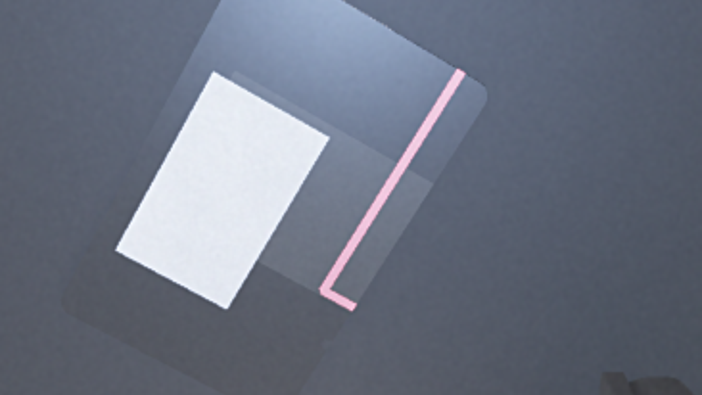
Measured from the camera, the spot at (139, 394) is 22 centimeters away.
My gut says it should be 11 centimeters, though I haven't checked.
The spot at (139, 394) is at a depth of 22 centimeters.
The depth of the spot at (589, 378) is 22 centimeters.
